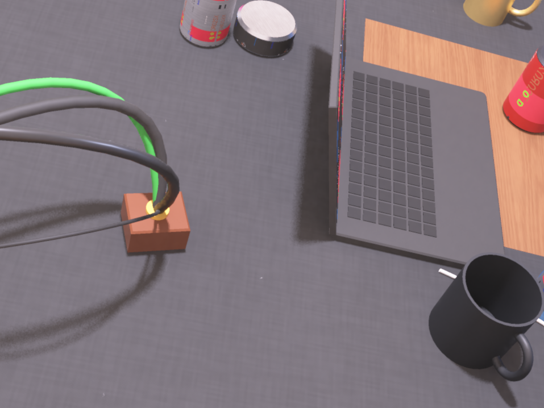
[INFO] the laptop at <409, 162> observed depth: 1048mm
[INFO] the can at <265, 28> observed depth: 1110mm
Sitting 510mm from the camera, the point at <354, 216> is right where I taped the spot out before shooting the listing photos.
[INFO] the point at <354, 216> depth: 510mm
